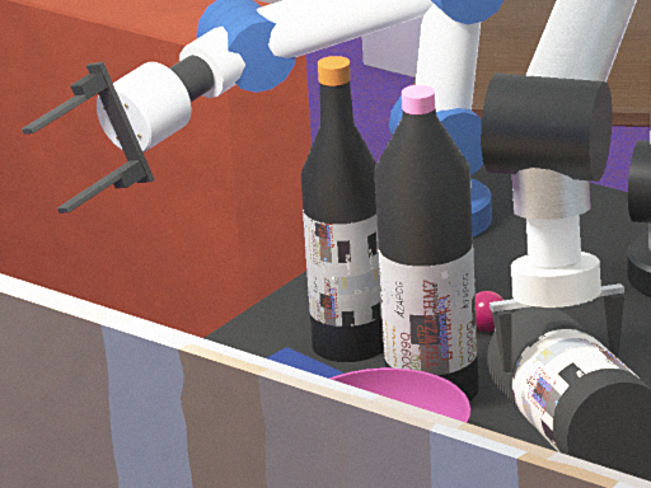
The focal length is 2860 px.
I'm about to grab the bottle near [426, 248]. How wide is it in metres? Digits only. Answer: 0.09
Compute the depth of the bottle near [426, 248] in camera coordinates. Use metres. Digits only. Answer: 2.61
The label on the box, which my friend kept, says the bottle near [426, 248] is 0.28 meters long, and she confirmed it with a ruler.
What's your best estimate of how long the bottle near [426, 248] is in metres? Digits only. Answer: 0.28
